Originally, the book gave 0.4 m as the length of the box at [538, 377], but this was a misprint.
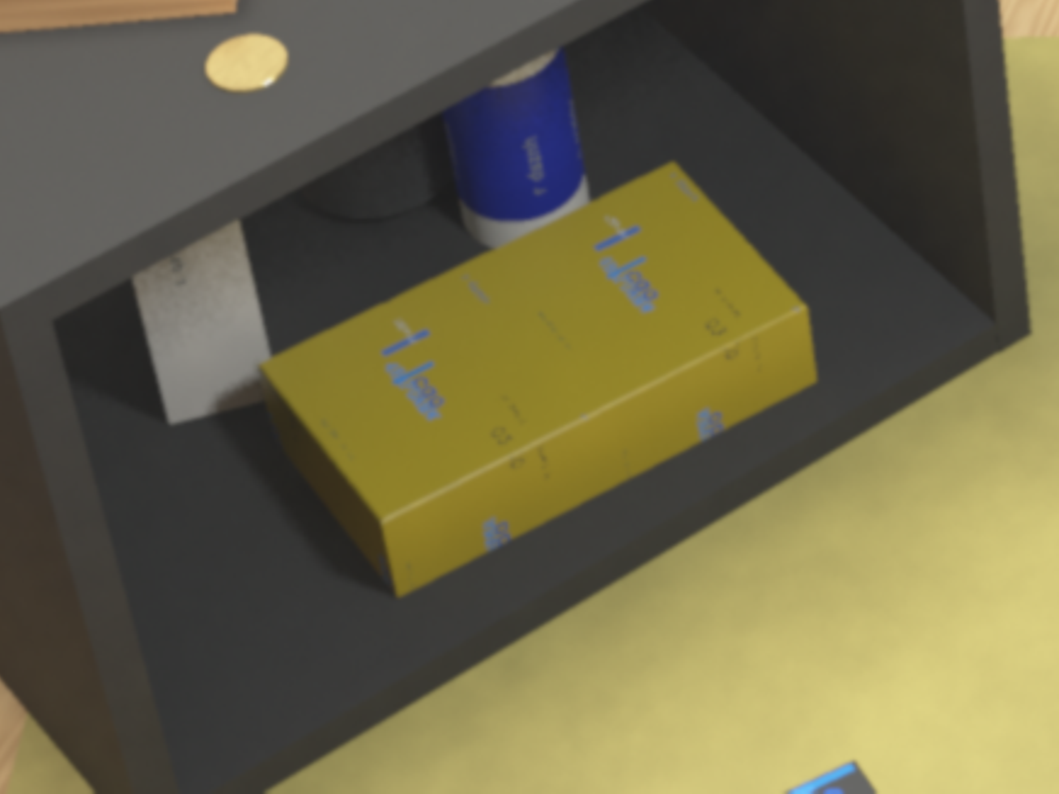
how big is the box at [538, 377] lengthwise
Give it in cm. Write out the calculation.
Depth ≈ 181.9 cm
Edges: (314, 488), (766, 262)
Apparent span = √((766 − 314)² + (488 − 262)²) = 505 px
Focal length ≈ 5130 px
Real span = depth × apparent span / focal length = 181.9 × 505 / 5130 = 17.9 cm
